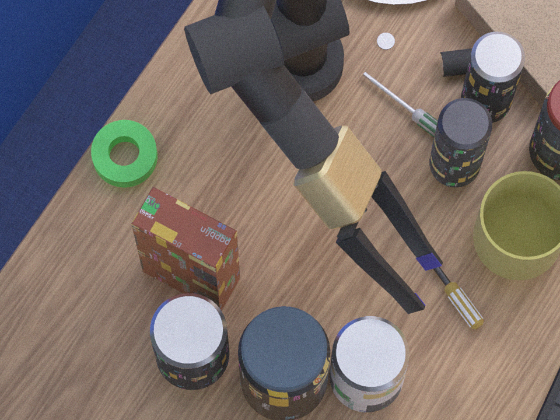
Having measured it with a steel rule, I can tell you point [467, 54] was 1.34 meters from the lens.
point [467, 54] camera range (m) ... 1.34
